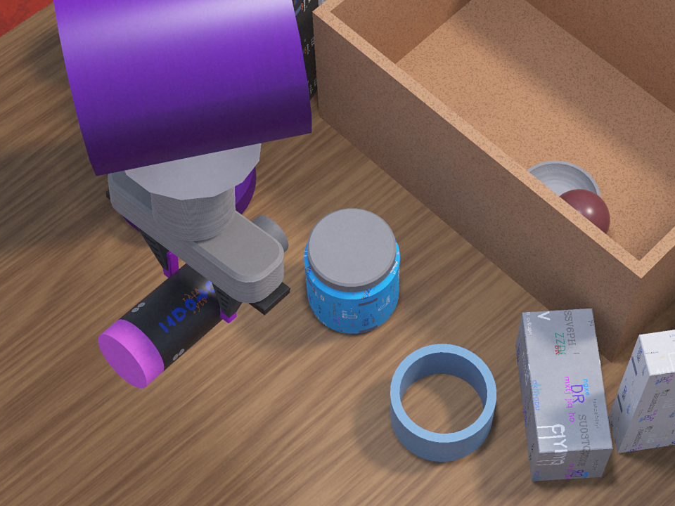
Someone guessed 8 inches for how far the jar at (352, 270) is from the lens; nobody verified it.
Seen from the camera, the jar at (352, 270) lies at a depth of 50 inches.
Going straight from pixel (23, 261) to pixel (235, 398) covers 10 inches.
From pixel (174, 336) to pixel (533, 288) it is 20 inches.
